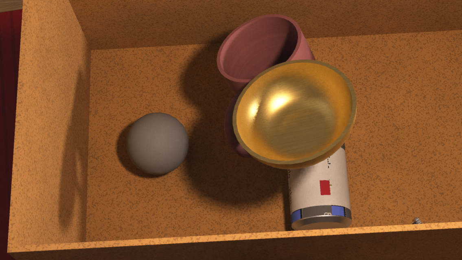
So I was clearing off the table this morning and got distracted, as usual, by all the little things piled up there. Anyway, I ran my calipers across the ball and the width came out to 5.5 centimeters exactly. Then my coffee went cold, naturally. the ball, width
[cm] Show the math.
Actual size = 5.5 cm (from the question)
There's nothing to calculate: the width is 5.5 cm.
